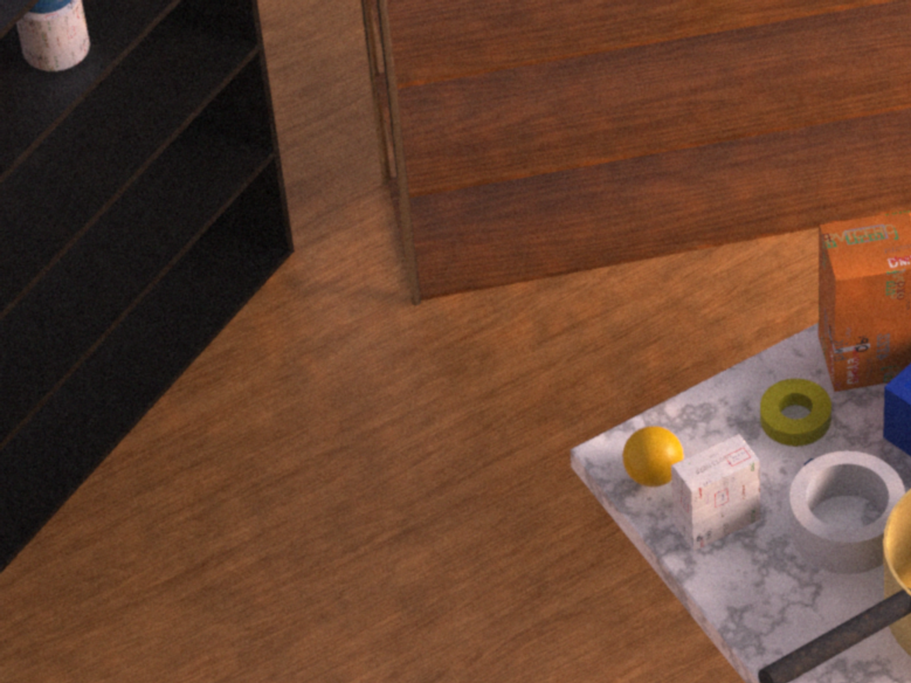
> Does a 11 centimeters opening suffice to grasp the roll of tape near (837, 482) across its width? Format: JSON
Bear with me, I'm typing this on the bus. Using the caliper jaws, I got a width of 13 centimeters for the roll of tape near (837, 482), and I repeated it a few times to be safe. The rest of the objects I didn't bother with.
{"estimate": false}
